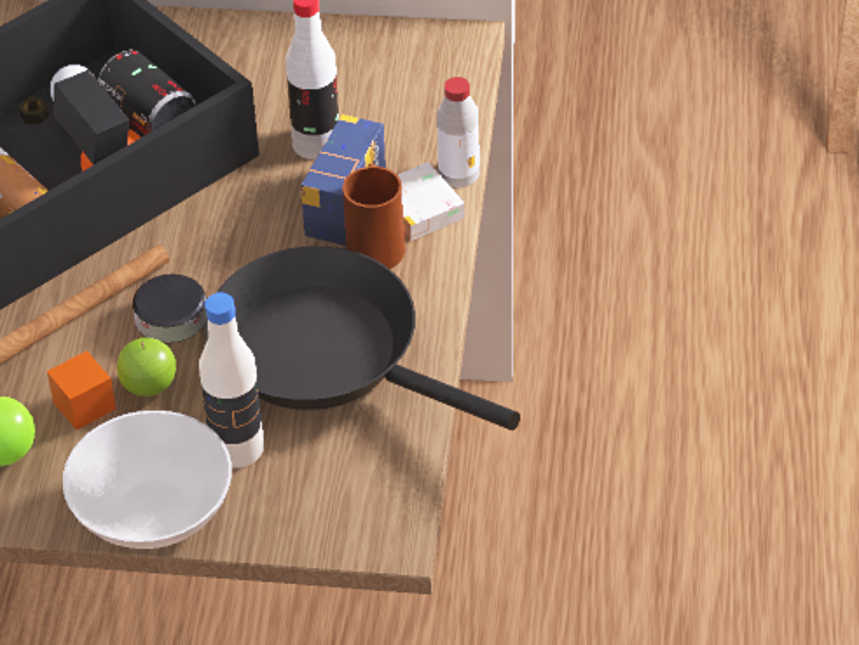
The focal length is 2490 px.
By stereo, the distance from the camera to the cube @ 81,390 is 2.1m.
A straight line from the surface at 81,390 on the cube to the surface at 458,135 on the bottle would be 0.4m long.
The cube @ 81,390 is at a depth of 2.1m.
